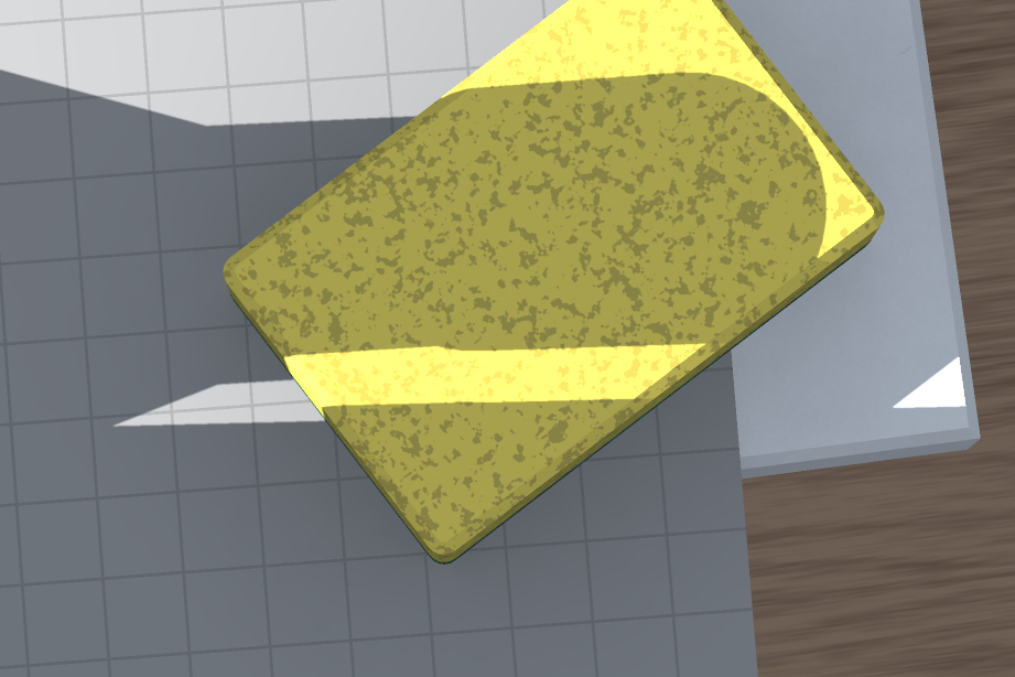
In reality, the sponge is 0.064 m wide.
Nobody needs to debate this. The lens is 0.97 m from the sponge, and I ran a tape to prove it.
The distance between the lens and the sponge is 0.97 m.
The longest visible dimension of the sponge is 0.097 m.
